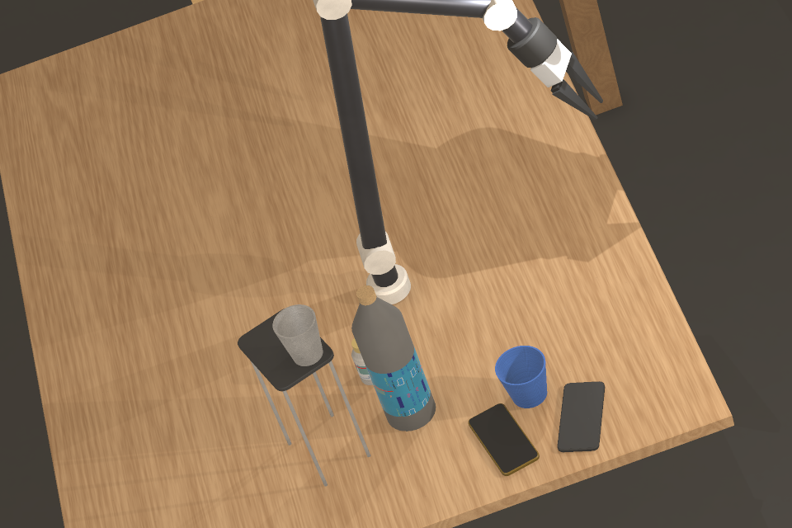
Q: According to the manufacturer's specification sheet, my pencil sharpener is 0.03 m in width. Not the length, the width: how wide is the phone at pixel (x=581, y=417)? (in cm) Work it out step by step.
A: Depth ≈ 390.3 cm
Endpoints: (561, 414), (601, 418)
Size in pixels = √((601 − 561)² + (418 − 414)²) = 40 px
Focal length ≈ 2330 px
Physical size = depth × size in pixels / focal length = 390.3 × 40 / 2330 = 6.7 cm
